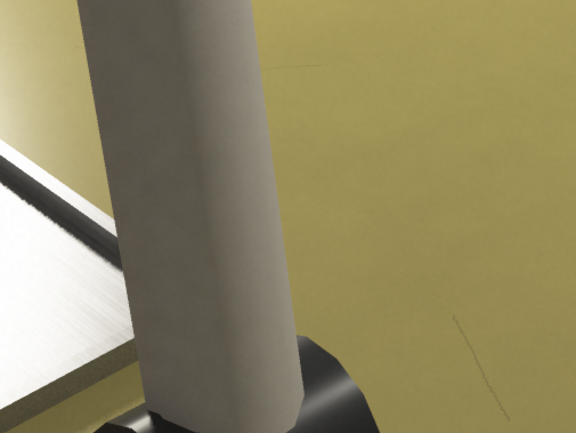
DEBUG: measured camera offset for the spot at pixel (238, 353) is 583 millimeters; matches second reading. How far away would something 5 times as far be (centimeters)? 291.5
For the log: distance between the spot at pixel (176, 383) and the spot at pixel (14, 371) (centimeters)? 19.6
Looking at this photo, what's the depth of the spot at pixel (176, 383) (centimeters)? 58.8
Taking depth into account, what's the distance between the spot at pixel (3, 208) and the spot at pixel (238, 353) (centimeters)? 28.1
